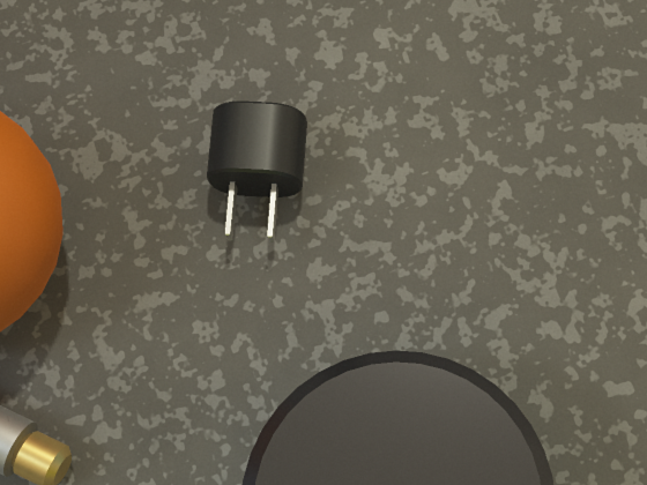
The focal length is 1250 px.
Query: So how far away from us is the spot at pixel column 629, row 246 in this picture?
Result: 384 millimetres
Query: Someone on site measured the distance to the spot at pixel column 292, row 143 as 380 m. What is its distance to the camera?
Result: It looks closer to 377 millimetres, so I'd double-check that 380 m.
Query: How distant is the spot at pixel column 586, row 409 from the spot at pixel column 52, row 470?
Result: 156 millimetres
